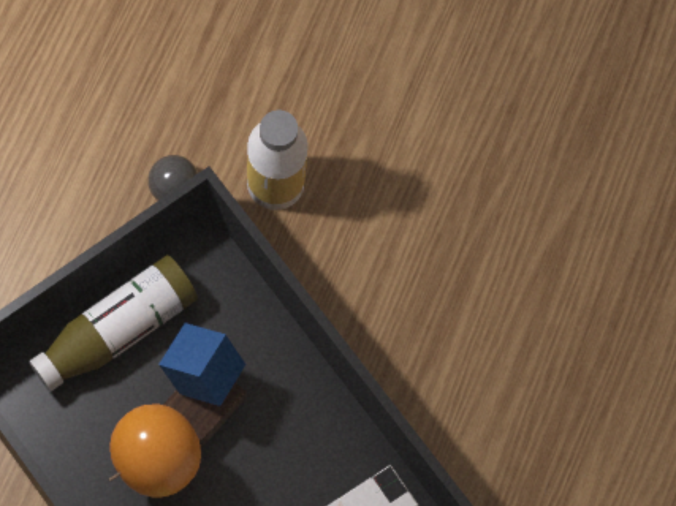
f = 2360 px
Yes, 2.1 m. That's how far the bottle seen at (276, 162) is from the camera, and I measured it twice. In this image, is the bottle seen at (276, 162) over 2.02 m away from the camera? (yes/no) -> yes
